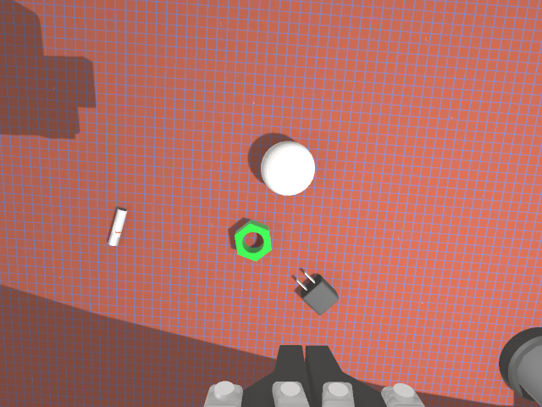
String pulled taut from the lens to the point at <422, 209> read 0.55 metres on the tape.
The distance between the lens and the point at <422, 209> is 0.55 metres.
